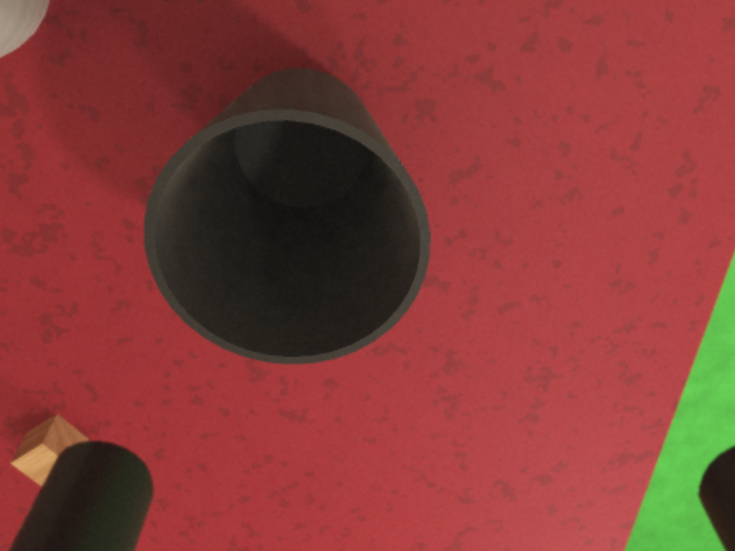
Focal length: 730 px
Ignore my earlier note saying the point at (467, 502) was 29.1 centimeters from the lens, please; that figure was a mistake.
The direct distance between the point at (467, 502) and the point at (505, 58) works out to 23.8 centimeters.
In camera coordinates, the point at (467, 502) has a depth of 39.6 centimeters.
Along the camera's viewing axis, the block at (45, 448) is 33.8 centimeters out.
